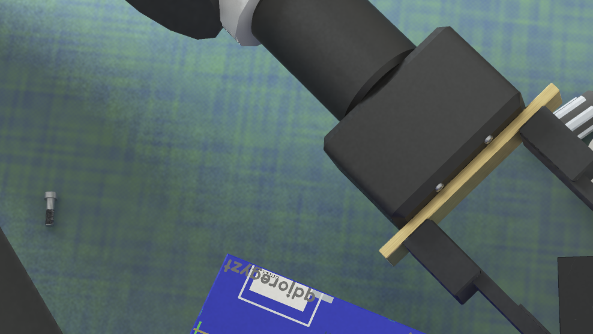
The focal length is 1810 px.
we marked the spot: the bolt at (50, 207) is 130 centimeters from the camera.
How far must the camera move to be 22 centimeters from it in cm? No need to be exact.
108 centimeters
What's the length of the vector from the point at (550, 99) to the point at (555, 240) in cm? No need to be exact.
About 20 centimeters
